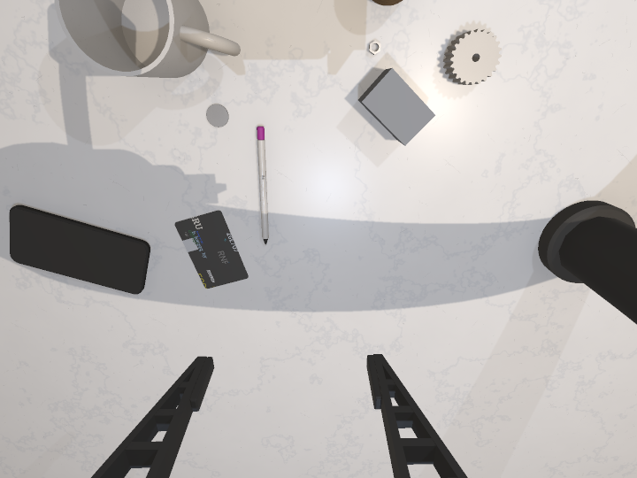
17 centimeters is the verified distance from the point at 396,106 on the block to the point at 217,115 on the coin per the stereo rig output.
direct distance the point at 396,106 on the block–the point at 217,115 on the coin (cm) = 17
